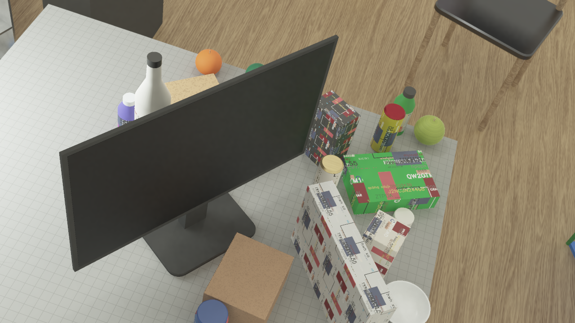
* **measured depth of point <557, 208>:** 2.9 m
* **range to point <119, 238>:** 1.4 m
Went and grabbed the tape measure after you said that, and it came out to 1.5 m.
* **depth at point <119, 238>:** 1.5 m
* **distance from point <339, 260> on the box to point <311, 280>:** 0.2 m
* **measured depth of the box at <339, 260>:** 1.5 m
